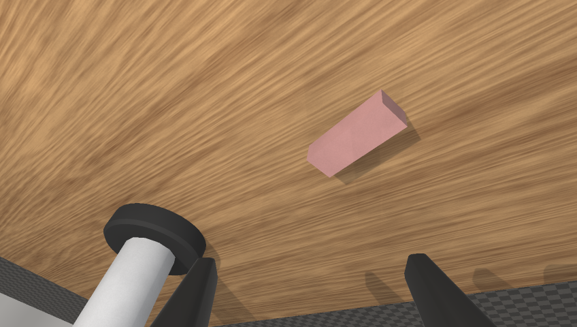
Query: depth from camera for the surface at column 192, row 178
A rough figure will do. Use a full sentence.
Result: Measured from the camera, the surface at column 192, row 178 is 0.23 m away.
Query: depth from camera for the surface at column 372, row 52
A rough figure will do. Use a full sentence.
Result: The range from the camera to the surface at column 372, row 52 is 0.15 m.
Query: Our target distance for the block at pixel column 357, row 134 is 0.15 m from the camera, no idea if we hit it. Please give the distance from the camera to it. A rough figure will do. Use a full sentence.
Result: Seen from the camera, the block at pixel column 357, row 134 lies at a depth of 0.16 m.
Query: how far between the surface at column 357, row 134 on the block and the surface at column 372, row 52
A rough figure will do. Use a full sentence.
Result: The distance from the surface at column 357, row 134 on the block to the surface at column 372, row 52 is 0.04 m.
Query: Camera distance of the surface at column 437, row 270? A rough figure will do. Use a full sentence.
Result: The surface at column 437, row 270 sits 0.11 m from the camera.
